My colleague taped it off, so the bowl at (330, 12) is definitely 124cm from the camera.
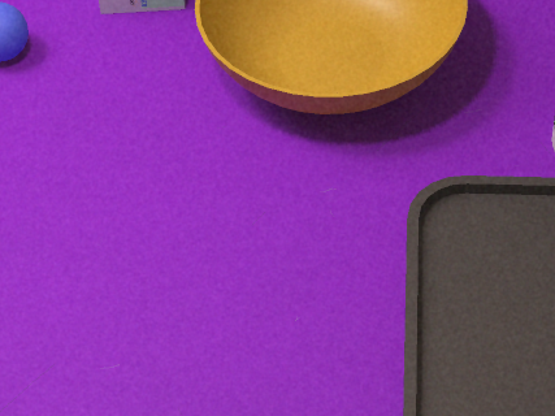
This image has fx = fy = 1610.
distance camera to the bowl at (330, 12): 124cm.
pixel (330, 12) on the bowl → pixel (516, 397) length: 37cm.
